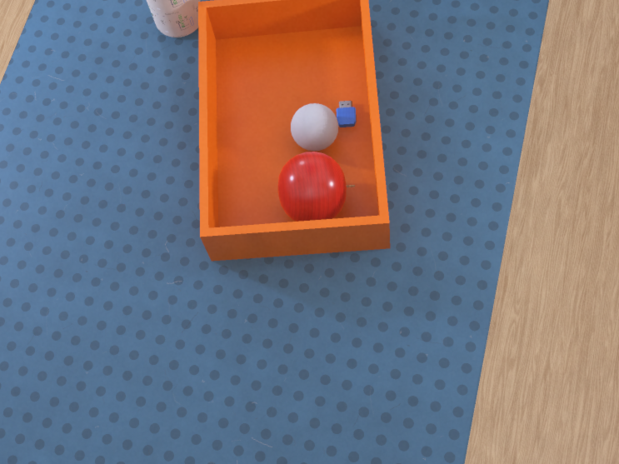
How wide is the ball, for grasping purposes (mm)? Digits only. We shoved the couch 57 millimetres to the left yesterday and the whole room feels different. 53
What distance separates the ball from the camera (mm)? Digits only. 1178
